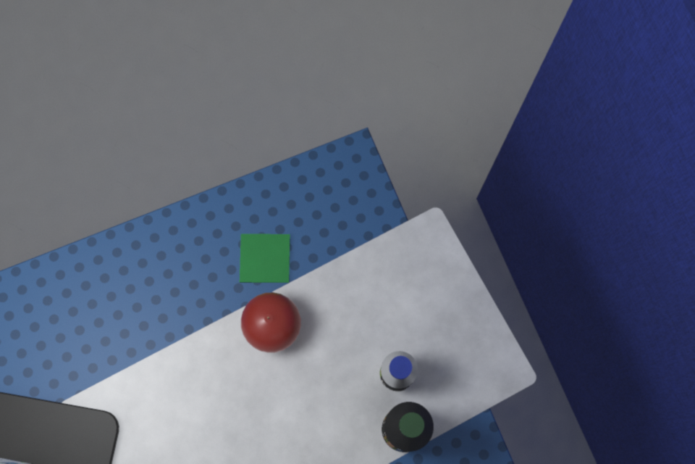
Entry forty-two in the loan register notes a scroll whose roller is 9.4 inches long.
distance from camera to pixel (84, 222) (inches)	92.5
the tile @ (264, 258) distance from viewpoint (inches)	56.1
